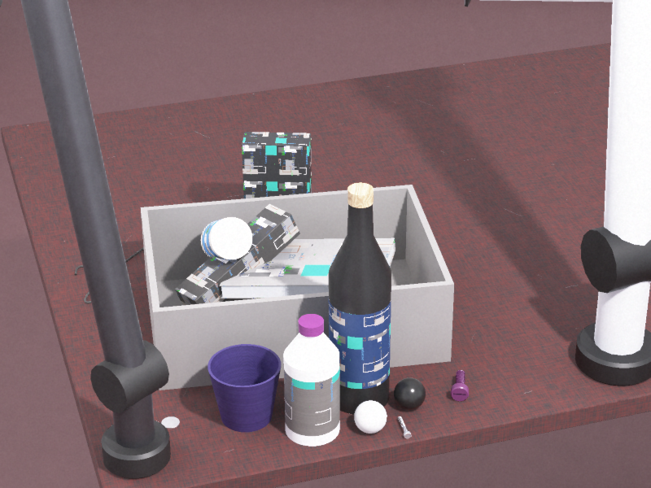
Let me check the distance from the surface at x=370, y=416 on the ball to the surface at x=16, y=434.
1.57 metres
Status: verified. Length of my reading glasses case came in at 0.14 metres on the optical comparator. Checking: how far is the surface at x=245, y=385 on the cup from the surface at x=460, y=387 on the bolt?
0.27 metres
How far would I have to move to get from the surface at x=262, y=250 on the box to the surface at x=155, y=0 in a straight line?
3.33 metres
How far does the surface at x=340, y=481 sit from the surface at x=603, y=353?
1.25 metres
